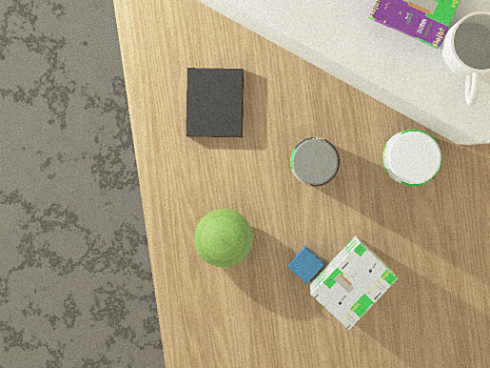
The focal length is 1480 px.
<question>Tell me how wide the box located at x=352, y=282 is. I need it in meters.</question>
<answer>Approximately 0.09 m.</answer>
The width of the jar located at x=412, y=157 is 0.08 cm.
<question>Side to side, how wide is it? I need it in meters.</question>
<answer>That 0.08 cm doesn't fit this picture. I'd estimate 0.08 m.</answer>
